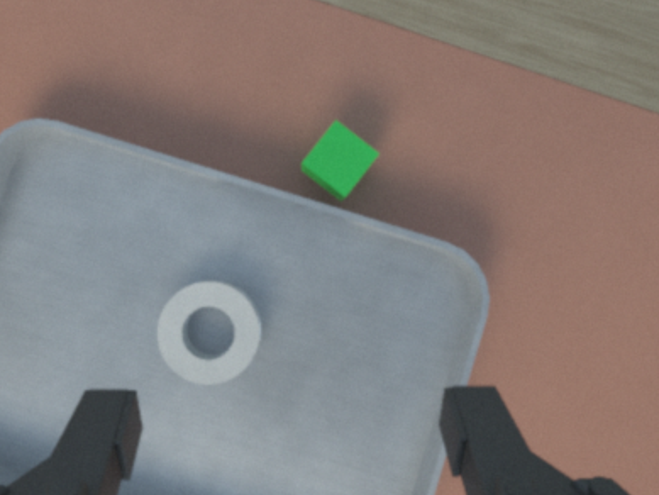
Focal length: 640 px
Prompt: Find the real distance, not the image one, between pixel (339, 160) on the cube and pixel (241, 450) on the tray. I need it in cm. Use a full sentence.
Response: Pixel (339, 160) on the cube and pixel (241, 450) on the tray are 18.9 cm apart.

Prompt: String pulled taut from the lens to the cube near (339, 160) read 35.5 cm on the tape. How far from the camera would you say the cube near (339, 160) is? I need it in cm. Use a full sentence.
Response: The distance from the camera to the cube near (339, 160) is 35.5 cm.

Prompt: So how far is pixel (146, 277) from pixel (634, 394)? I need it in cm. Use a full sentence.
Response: Taking depth into account, pixel (146, 277) and pixel (634, 394) are 30 cm apart.

